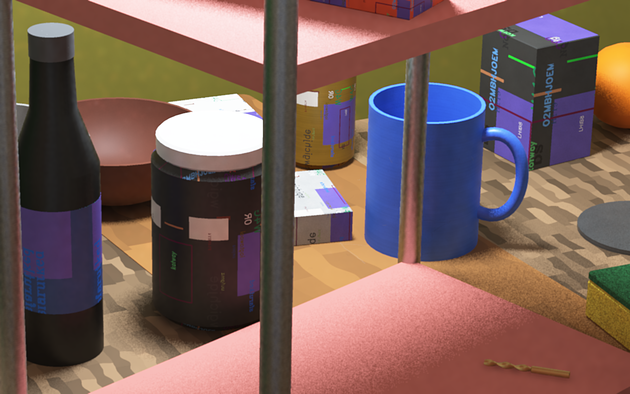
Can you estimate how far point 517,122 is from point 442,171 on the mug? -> Approximately 22 centimetres.
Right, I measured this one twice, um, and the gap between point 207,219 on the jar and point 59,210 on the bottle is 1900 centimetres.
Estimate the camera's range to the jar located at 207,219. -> Approximately 138 centimetres.
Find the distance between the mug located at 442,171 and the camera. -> Approximately 150 centimetres.
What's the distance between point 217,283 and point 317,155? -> Approximately 31 centimetres.
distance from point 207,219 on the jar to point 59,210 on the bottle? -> That 1900 centimetres doesn't fit this picture. I'd estimate 11 centimetres.
